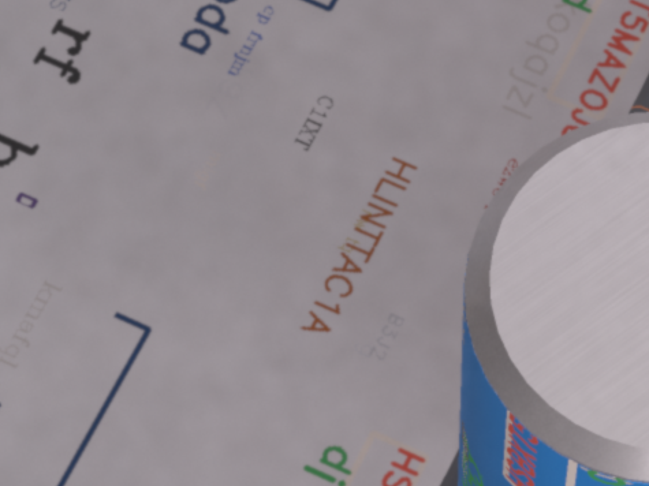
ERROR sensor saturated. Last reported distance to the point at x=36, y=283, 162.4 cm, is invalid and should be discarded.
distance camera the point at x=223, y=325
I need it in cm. About 138.6 cm.
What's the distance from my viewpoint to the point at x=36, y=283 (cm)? Somewhere near 139.6 cm.
